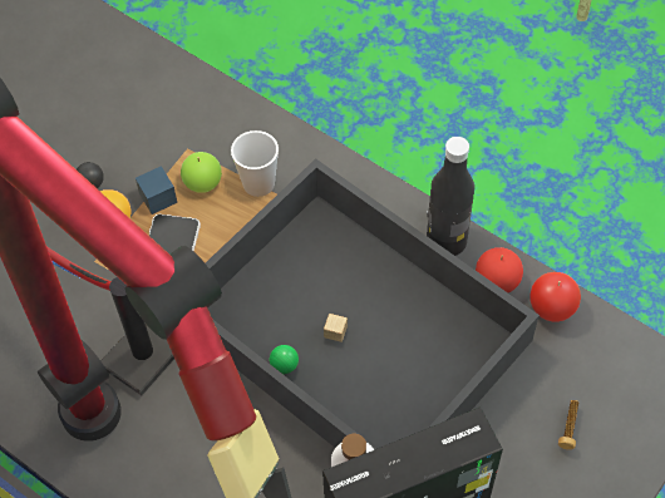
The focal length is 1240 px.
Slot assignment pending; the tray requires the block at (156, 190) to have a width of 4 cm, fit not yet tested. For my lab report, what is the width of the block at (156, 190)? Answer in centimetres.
5 cm

